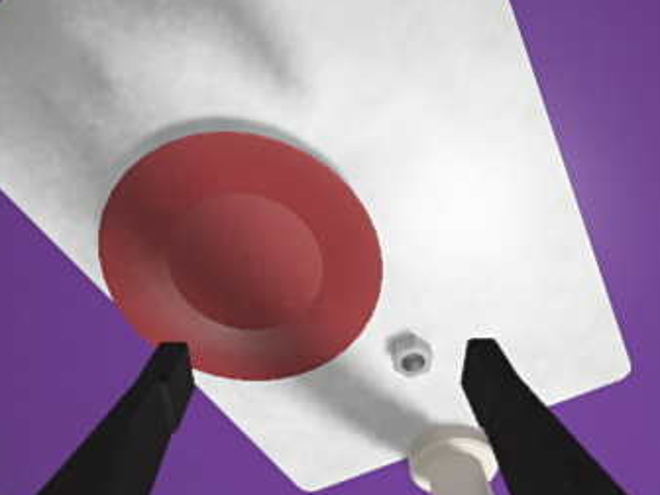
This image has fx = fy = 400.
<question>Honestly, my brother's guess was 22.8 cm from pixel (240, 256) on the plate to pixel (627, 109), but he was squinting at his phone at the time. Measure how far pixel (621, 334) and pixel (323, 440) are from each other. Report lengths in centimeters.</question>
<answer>30.1</answer>
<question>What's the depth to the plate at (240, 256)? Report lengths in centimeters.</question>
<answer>32</answer>
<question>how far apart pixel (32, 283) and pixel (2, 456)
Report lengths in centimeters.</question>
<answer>24.8</answer>
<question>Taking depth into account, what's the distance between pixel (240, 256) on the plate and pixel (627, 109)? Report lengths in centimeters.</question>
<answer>29.2</answer>
